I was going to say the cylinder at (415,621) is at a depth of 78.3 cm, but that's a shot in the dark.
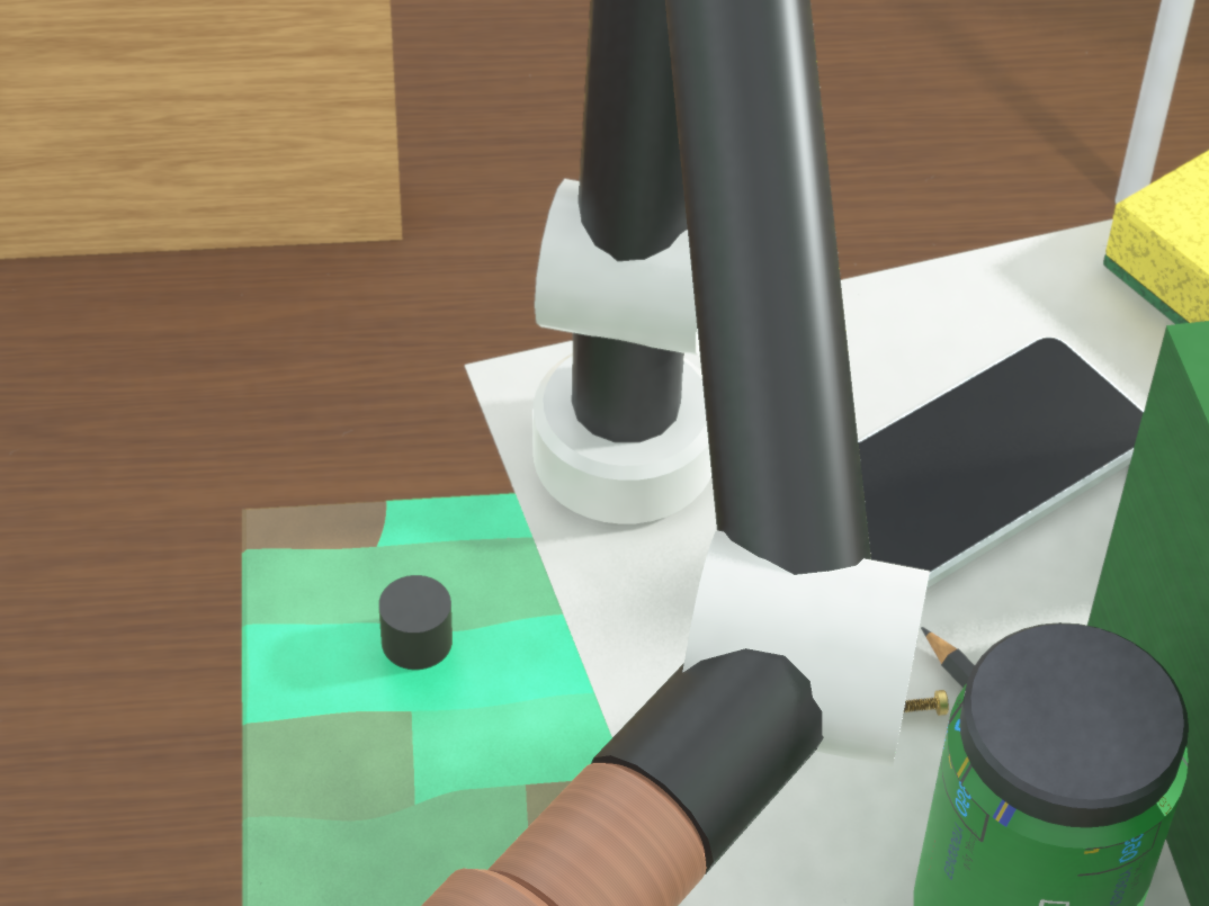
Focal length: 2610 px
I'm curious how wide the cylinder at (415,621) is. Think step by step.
Depth ~ 97.4 cm
Opposite edges: (379, 624), (451, 620)
Size in pixels = sqrt((451 - 379)**2 + (624 - 620)**2) = 72 px
Real size = depth * size in pixels / focal length = 97.4 * 72 / 2610 = 2.7 cm
